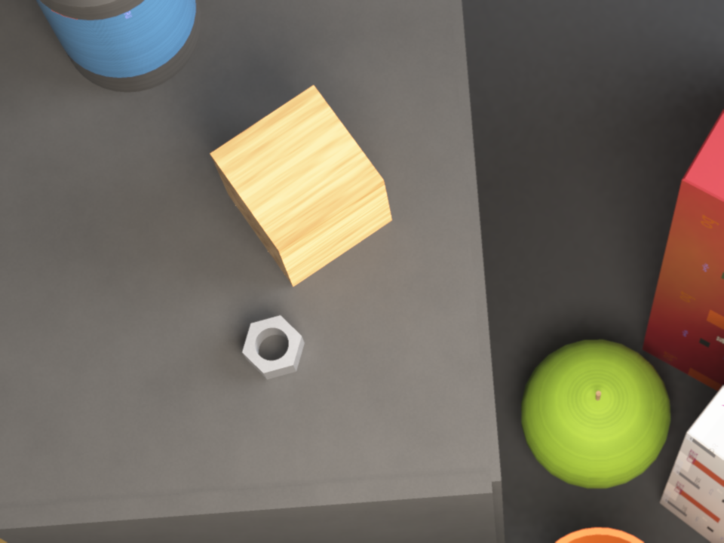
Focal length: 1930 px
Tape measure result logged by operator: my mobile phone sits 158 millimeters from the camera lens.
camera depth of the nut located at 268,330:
703 millimeters
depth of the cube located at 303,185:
678 millimeters
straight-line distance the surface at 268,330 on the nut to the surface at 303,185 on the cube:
59 millimeters
